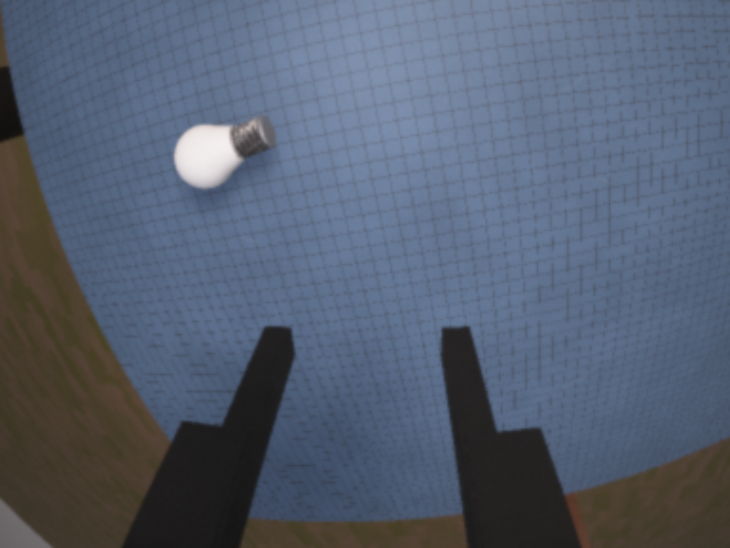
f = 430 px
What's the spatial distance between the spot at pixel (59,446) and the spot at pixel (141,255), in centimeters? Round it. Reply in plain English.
Between the spot at pixel (59,446) and the spot at pixel (141,255), the distance is 246 cm.
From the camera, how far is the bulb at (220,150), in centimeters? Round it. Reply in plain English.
The bulb at (220,150) sits 18 cm from the camera.
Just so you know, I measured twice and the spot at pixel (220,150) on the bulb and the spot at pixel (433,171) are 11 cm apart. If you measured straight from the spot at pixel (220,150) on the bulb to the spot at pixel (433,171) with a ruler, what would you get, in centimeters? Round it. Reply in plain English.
A straight line from the spot at pixel (220,150) on the bulb to the spot at pixel (433,171) would be 11 cm long.
